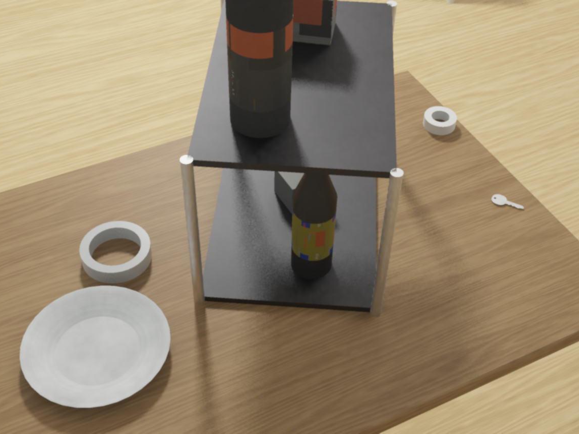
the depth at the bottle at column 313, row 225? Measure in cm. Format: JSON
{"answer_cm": 112.1}

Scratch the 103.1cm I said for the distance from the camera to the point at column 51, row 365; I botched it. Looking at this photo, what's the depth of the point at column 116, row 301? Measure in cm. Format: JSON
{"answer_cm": 116.1}

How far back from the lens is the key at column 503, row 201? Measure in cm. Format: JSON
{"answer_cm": 133.1}

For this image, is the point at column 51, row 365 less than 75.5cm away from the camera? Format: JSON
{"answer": false}

